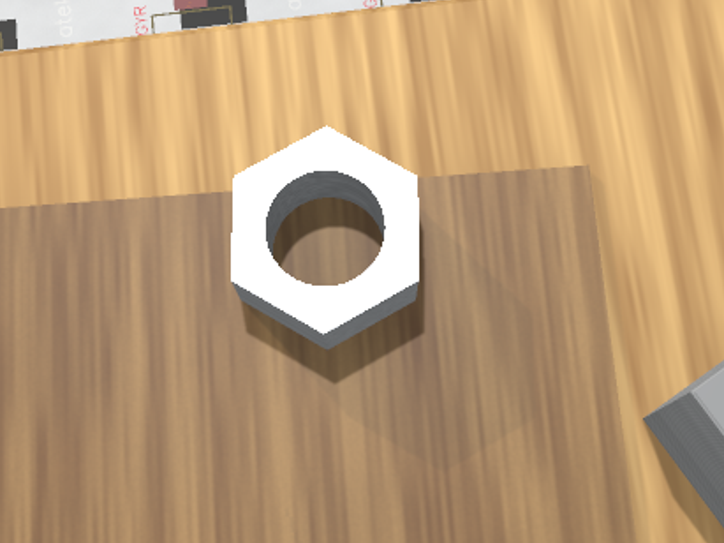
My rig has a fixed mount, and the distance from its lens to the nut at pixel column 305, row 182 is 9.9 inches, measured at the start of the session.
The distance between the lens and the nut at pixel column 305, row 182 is 9.9 inches.
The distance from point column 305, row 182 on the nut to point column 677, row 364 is 3.3 inches.
